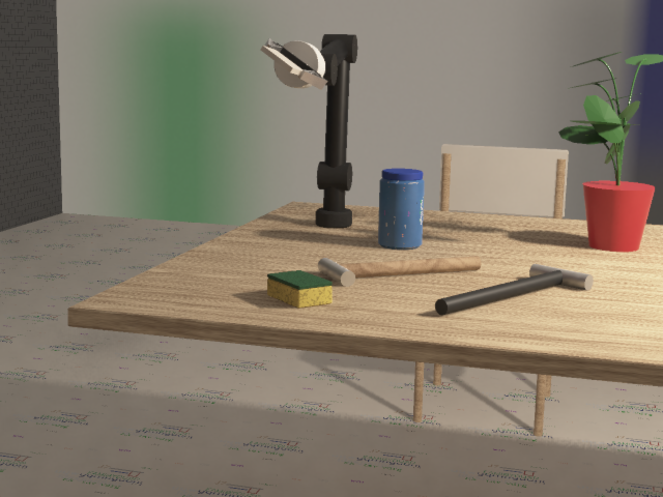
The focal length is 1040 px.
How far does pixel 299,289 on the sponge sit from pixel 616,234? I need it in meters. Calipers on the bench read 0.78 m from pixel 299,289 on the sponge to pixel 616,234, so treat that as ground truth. 0.78
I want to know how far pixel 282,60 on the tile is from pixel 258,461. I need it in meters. 1.54
